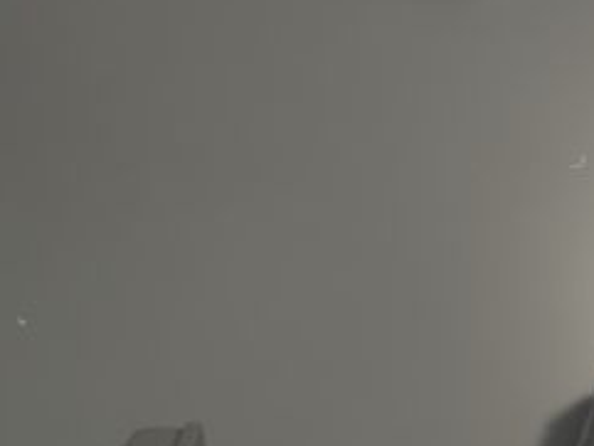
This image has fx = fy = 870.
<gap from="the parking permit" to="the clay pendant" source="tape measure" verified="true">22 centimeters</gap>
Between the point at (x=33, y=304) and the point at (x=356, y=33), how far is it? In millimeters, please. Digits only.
116

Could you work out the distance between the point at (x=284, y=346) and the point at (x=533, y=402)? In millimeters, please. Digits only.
62

